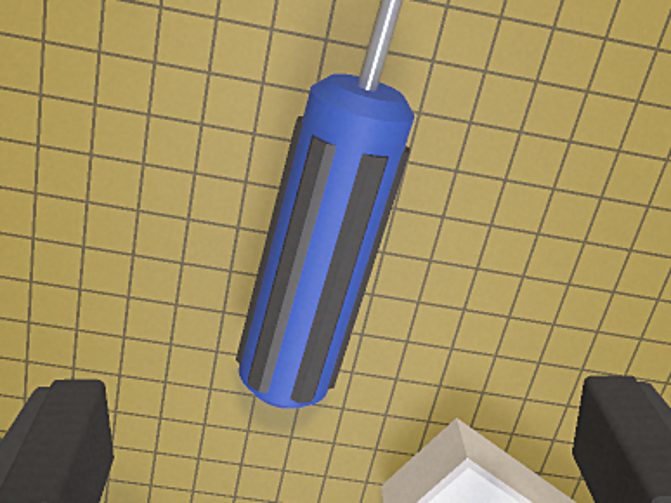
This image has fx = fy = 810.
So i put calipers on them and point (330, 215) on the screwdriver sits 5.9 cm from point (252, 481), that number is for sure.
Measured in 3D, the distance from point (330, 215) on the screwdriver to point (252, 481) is 5.9 cm.
